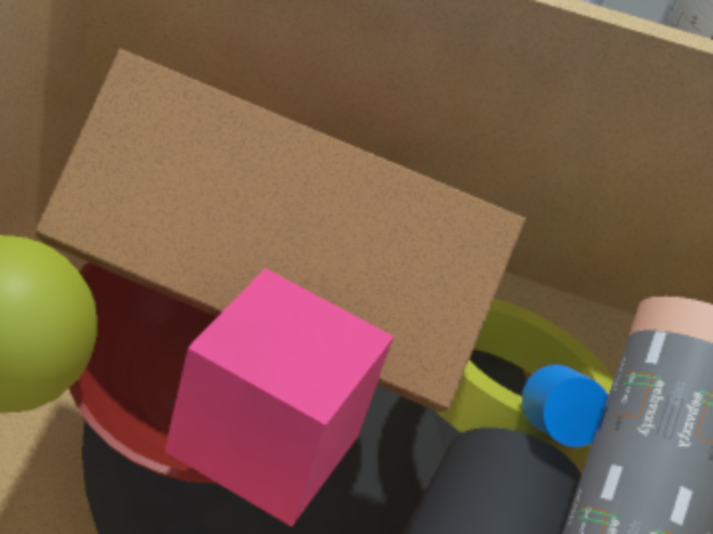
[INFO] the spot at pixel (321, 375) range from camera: 47.7 cm
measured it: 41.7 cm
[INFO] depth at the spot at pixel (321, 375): 41.7 cm
